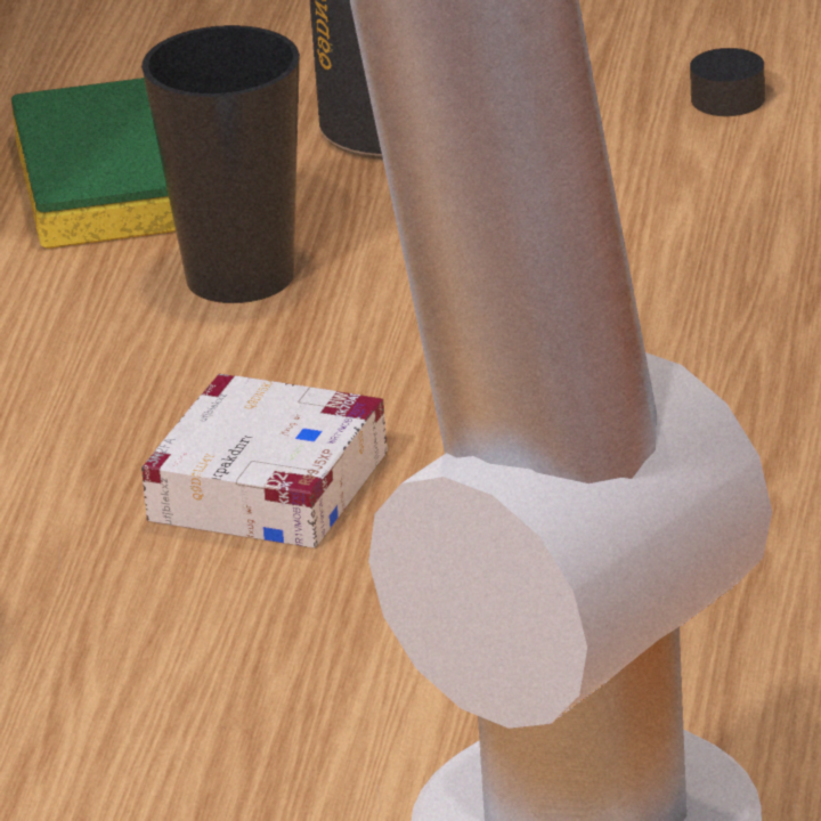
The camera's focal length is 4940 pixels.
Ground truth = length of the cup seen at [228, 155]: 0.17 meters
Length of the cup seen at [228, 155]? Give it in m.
0.17
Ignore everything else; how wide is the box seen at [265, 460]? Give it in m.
0.12
